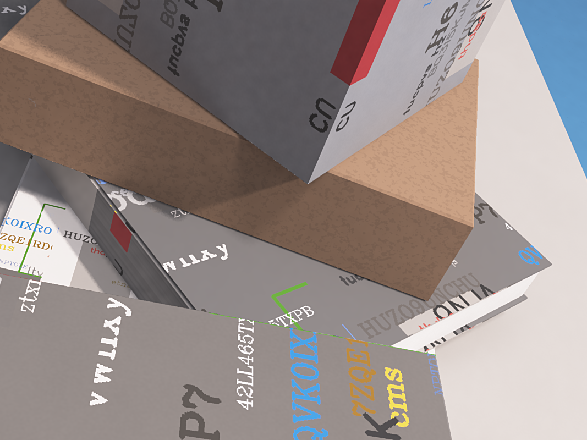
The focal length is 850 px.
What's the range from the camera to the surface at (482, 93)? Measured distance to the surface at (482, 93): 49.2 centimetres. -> 49.2 centimetres
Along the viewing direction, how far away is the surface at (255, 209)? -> 28.1 centimetres
